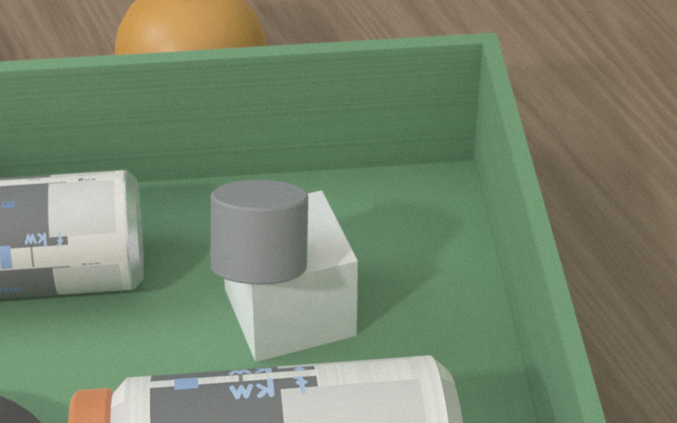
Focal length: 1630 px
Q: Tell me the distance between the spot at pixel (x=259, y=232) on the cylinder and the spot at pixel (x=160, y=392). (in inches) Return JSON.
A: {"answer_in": 3.5}
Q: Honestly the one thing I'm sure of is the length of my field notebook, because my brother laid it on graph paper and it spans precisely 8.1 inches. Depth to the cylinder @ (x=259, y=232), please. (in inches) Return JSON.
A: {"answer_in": 25.2}
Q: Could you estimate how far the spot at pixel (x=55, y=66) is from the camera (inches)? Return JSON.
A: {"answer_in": 28.9}
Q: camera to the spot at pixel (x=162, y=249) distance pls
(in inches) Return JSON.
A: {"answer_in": 29.6}
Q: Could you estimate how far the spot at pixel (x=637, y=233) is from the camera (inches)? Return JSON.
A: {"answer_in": 30.1}
